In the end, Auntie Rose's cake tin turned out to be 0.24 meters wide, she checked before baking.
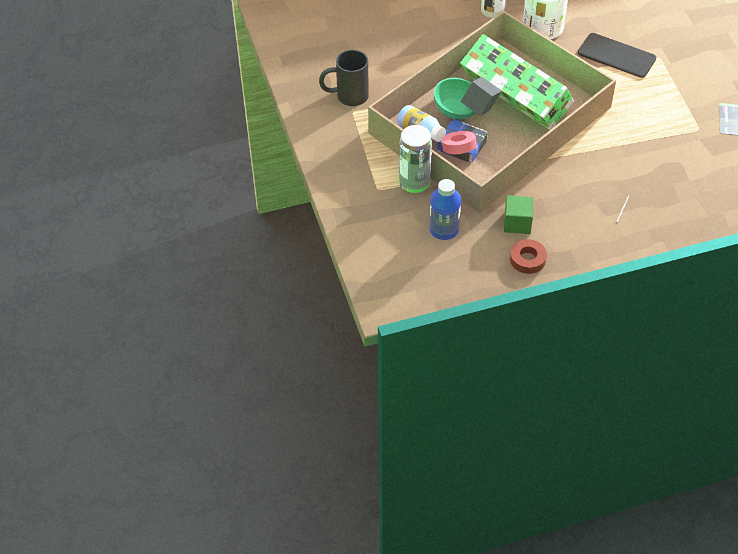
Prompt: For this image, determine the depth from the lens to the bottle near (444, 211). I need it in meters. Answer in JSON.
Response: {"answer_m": 2.35}

